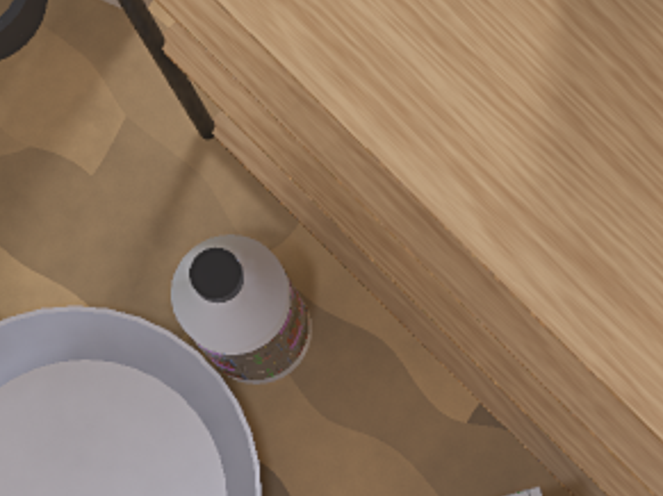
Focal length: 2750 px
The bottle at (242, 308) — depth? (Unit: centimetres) The bottle at (242, 308) sits about 159.5 cm away.
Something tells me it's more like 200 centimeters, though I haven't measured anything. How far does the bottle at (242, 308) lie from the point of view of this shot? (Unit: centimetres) 159.5 cm or so.
